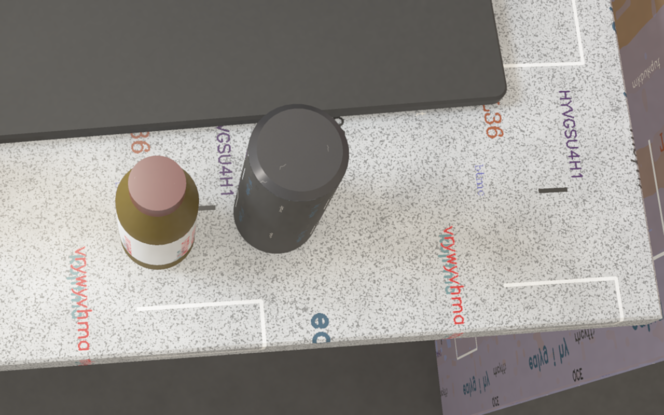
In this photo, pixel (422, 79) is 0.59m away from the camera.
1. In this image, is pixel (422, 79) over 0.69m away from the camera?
Nope.
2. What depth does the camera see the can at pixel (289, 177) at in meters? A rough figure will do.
0.46m.
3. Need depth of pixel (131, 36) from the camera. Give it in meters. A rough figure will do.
0.57m.
